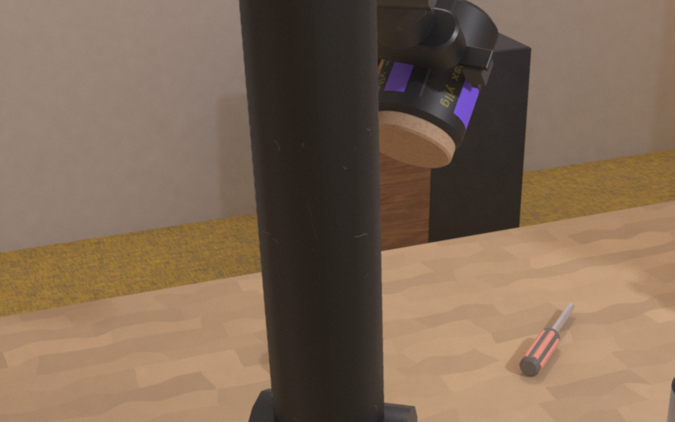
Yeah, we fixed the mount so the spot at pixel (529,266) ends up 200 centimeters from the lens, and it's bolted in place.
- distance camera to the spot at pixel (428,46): 129.4 centimeters.
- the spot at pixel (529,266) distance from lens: 200 centimeters.
